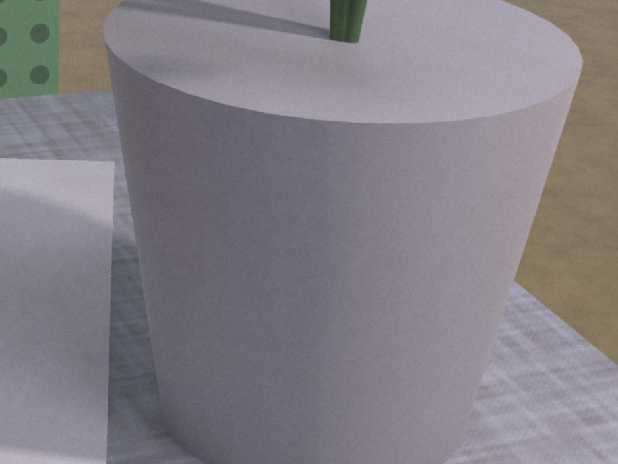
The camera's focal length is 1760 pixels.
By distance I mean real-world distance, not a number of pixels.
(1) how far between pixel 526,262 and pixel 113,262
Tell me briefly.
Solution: The straight-line distance between pixel 526,262 and pixel 113,262 is 205.9 centimeters.
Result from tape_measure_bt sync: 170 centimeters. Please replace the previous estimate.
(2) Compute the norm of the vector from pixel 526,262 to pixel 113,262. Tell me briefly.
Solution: The distance from pixel 526,262 to pixel 113,262 is 170 centimeters.
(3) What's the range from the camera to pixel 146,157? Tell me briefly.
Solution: Measured from the camera, pixel 146,157 is 33.4 centimeters away.
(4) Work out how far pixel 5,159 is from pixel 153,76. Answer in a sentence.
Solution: The vector from pixel 5,159 to pixel 153,76 has a length of 18.6 centimeters.
